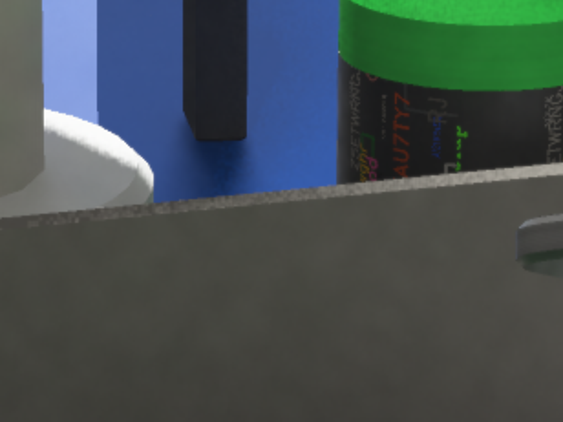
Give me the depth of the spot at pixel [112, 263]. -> 81.1 cm.
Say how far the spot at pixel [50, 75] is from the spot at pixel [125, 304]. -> 192.5 cm.
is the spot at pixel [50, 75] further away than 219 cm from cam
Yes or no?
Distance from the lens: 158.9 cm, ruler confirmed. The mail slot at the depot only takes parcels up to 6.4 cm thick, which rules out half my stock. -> No.
